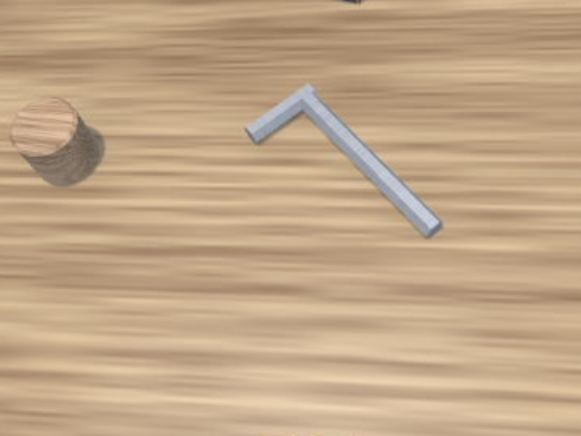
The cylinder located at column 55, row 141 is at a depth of 218mm.
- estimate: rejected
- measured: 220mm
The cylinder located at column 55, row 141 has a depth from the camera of 220mm.
